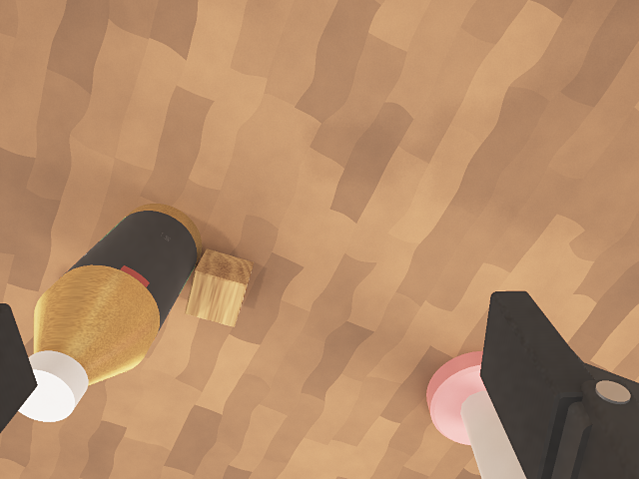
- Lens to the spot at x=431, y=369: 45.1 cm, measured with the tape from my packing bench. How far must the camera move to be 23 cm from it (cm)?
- 22.1 cm
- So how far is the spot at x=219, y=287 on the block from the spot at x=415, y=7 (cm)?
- 24.9 cm
